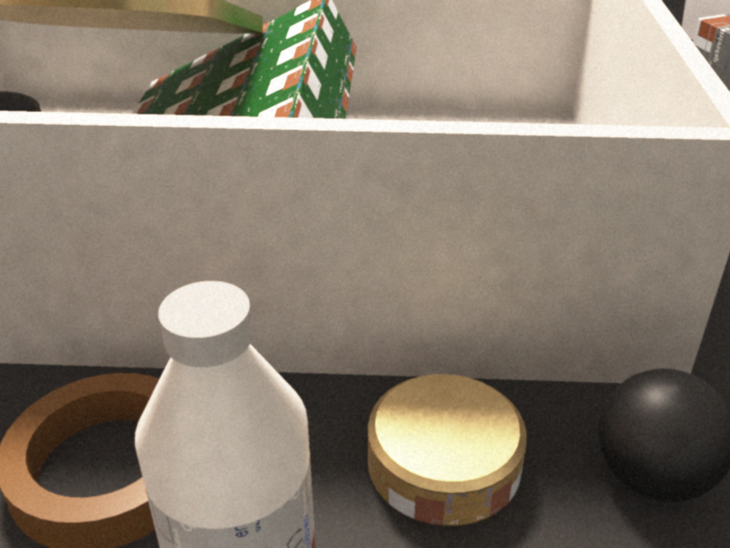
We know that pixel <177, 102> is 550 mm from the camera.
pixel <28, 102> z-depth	517 mm
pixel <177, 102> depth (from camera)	550 mm
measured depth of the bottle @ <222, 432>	231 mm
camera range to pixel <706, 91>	379 mm
